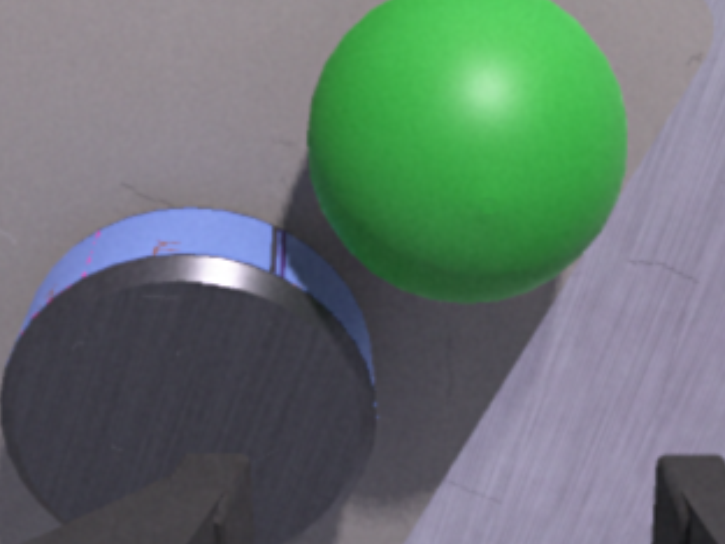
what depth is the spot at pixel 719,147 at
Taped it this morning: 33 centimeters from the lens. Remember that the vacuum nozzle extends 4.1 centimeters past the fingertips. 33 centimeters
